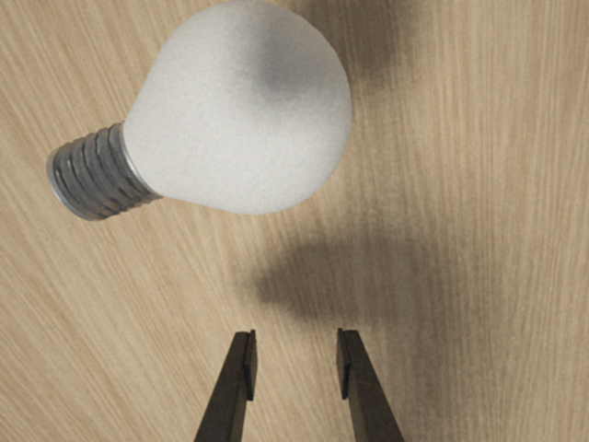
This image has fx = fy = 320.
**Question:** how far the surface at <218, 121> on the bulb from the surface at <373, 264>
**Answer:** roughly 108 mm

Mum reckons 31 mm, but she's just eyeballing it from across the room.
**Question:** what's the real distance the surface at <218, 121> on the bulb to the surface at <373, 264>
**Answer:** roughly 108 mm

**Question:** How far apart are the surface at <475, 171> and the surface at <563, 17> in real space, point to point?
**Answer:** roughly 59 mm

